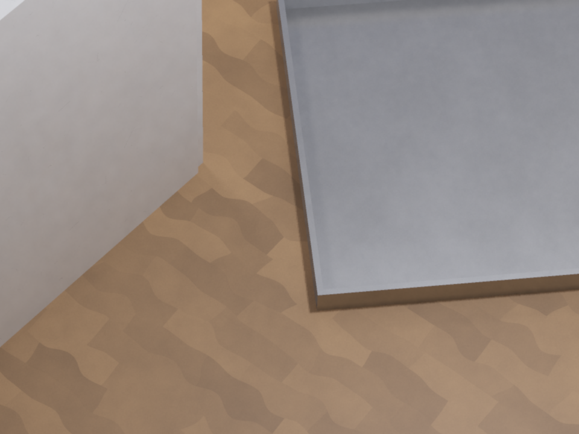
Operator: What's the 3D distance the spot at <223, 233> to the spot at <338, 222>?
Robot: Approximately 0.08 m.
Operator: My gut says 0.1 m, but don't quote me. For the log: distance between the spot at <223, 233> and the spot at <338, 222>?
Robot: Approximately 0.08 m.
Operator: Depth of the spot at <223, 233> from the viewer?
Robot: Approximately 1.91 m.
